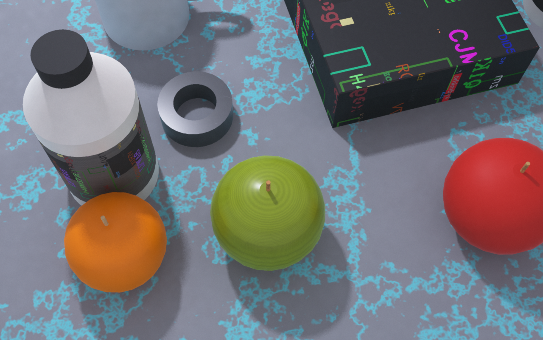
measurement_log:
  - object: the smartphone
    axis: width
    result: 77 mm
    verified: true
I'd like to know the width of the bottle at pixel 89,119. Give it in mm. 63
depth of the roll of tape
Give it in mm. 493
